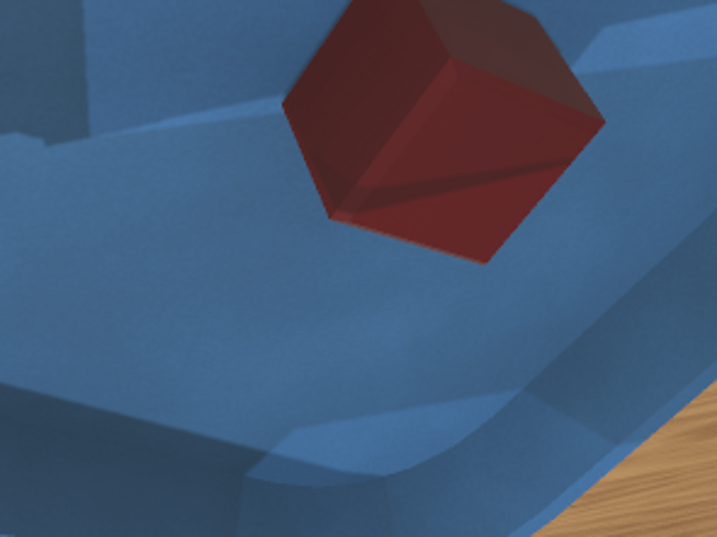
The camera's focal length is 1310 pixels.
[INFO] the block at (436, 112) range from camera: 155 mm
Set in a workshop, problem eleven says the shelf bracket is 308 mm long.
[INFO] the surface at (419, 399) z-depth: 240 mm
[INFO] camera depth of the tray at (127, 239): 191 mm
